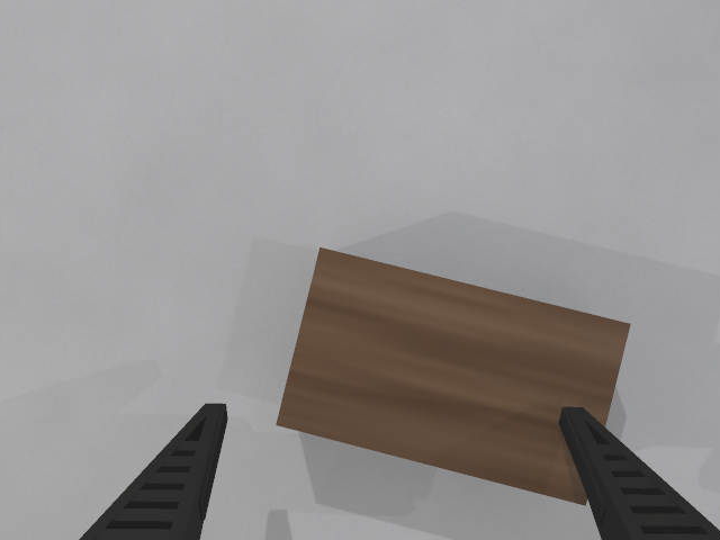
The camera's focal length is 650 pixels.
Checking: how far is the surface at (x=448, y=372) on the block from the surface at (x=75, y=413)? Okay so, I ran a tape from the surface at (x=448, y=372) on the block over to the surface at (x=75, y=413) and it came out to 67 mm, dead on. 67 mm
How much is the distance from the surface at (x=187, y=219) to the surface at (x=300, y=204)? approx. 20 mm
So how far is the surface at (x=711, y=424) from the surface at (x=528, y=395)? approx. 40 mm
